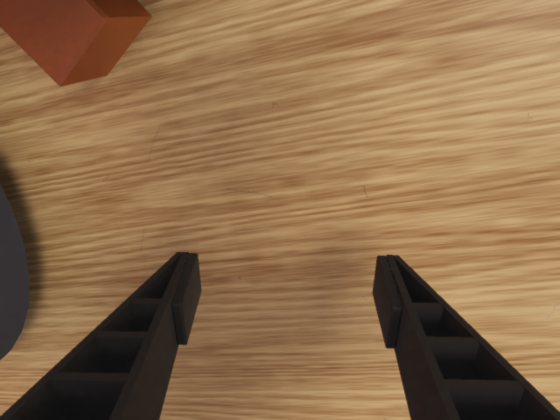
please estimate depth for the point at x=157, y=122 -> ~14.6 cm
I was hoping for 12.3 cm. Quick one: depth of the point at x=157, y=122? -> ~14.6 cm
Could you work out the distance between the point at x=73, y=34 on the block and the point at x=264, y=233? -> ~8.1 cm
